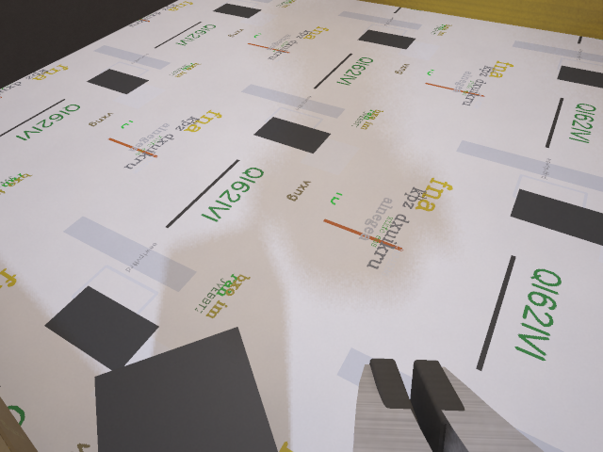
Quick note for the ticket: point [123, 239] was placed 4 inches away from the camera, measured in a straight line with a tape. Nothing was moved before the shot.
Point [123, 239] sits 4 inches from the camera.
